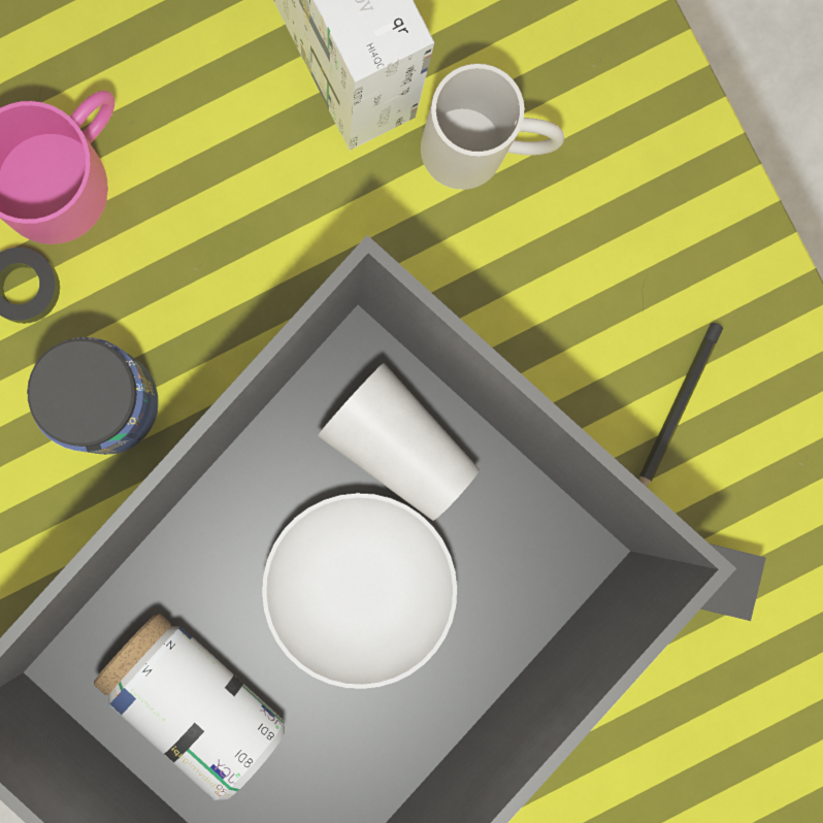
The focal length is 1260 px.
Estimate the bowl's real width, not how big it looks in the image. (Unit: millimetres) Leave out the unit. 144
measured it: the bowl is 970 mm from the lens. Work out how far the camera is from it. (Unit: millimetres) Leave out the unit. 970
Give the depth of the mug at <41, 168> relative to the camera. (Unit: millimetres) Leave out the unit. 979
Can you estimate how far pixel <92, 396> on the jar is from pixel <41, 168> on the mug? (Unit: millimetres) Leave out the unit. 222
